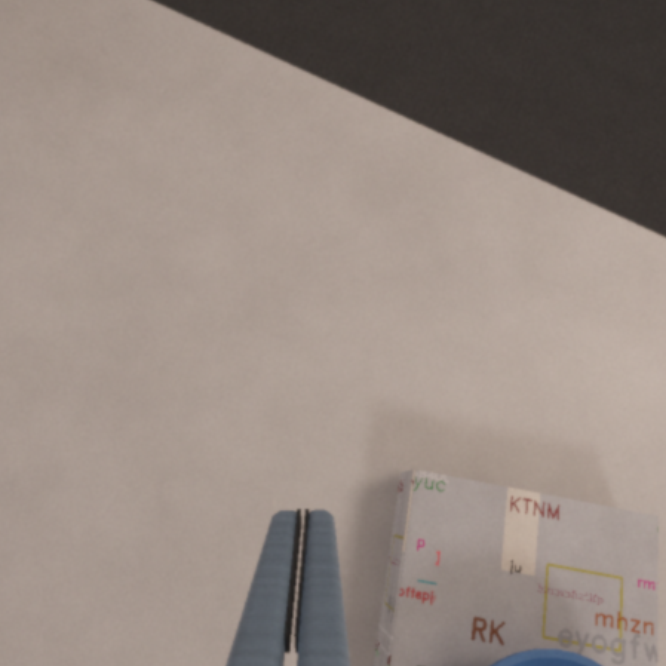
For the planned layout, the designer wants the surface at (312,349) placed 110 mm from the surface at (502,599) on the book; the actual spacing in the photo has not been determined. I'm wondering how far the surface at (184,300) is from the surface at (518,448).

Roughly 193 mm.

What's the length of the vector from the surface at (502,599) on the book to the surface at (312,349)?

Roughly 148 mm.

